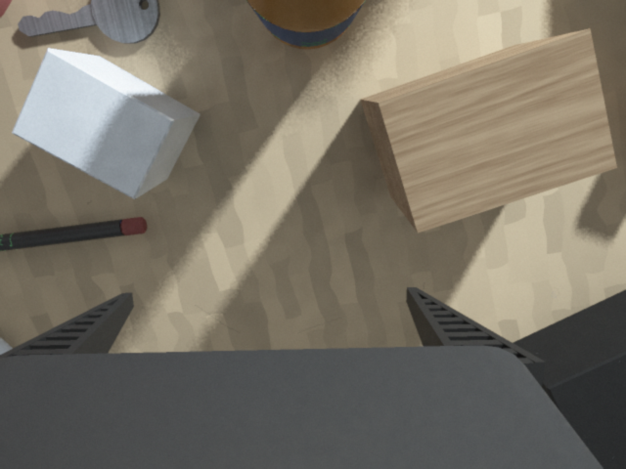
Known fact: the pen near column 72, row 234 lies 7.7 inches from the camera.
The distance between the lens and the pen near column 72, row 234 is 7.7 inches.
